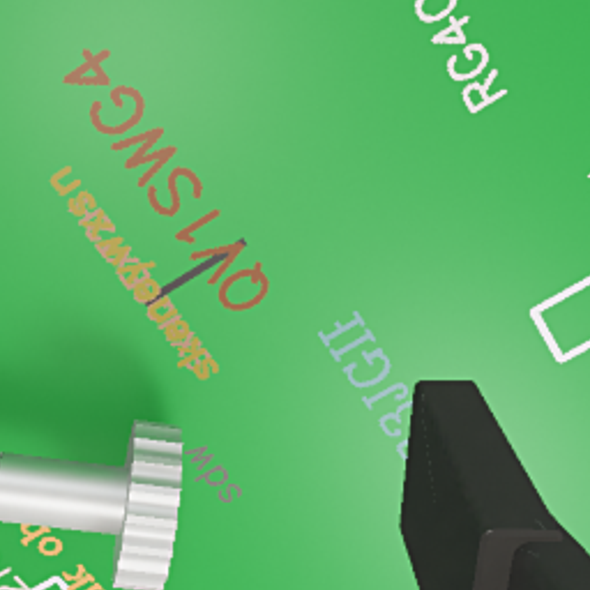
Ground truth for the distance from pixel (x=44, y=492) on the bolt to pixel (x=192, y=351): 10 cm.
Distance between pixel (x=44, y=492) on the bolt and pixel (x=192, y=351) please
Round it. 10 cm
